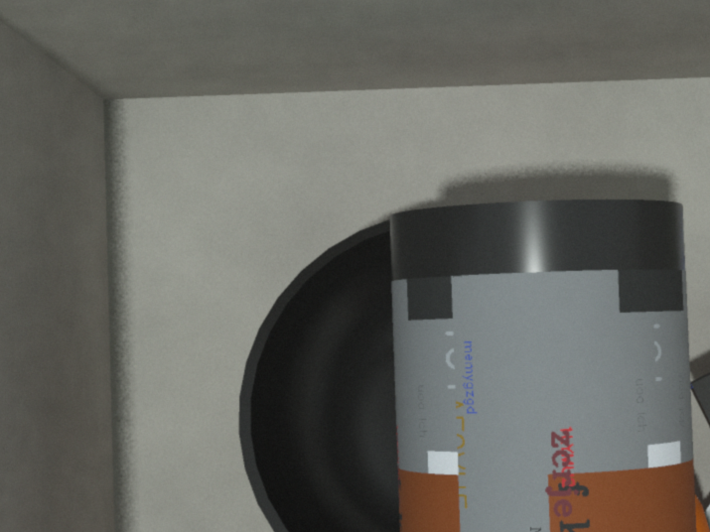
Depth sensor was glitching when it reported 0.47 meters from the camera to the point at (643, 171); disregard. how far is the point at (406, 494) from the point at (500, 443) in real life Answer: 0.031 meters.
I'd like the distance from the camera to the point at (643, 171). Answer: 0.539 meters.
